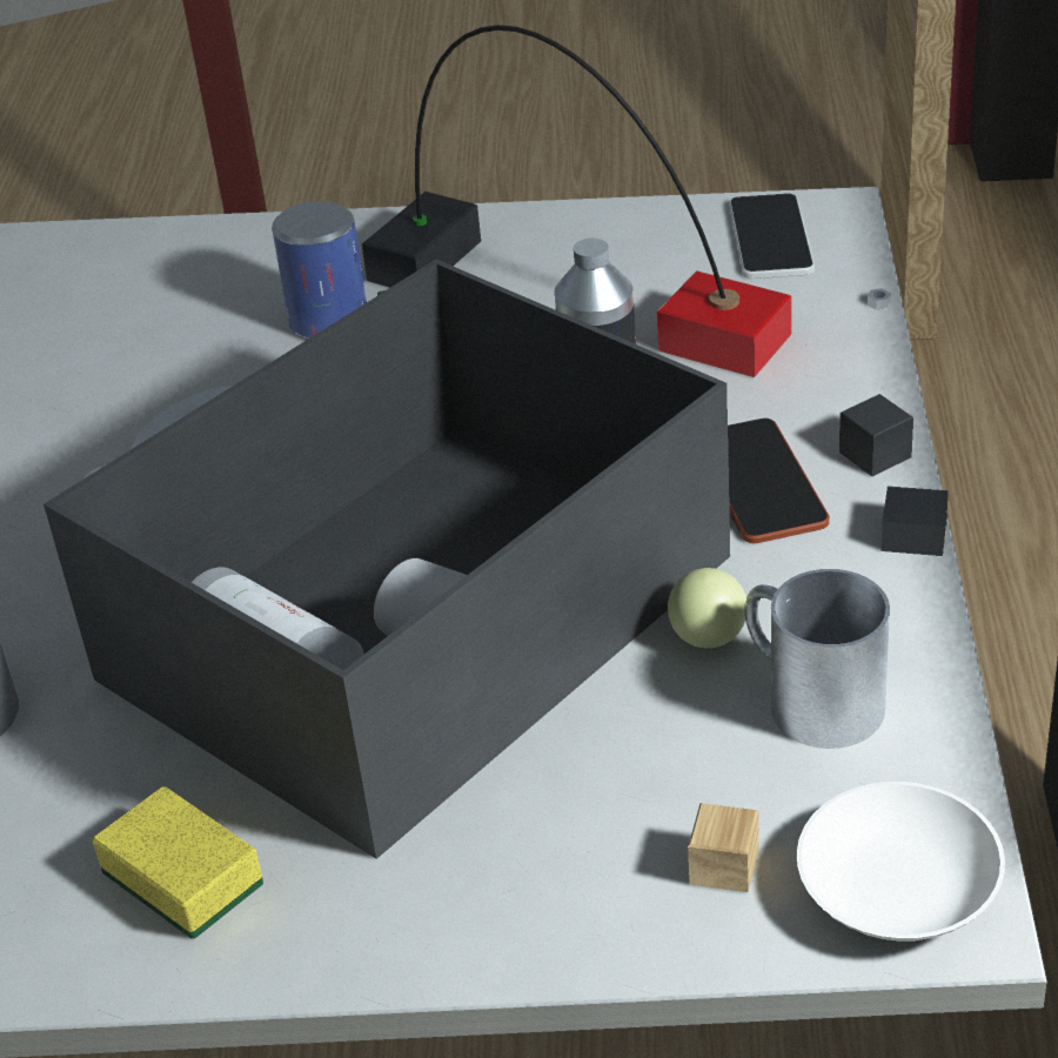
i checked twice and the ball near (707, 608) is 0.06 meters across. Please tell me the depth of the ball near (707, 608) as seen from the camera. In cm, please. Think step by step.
Real span ≈ 6.0 cm, as given
Edge pixels: (668, 607), (743, 607)
Span in pixels = 743 − 668 = 75 px
Focal length ≈ 2070 px
Distance = focal length × real span ÷ span in pixels = 2070 × 6.0 ÷ 75 = 165.6 cm
